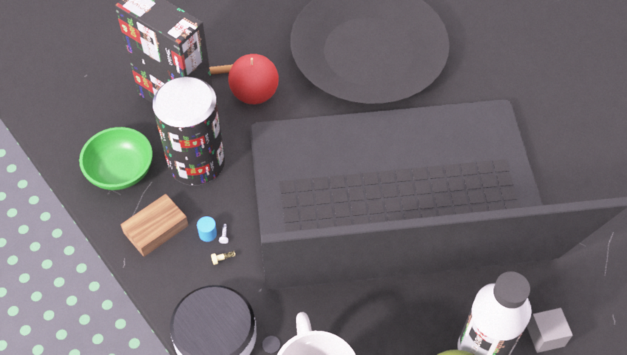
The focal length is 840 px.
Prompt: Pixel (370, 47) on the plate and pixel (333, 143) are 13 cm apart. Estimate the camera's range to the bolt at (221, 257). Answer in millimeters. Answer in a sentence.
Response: Seen from the camera, the bolt at (221, 257) lies at a depth of 723 mm.

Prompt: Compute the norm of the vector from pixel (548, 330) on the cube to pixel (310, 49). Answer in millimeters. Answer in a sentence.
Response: Going straight from pixel (548, 330) on the cube to pixel (310, 49) covers 361 mm.

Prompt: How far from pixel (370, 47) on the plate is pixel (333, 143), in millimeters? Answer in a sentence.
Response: The 3D distance between pixel (370, 47) on the plate and pixel (333, 143) comes to 130 mm.

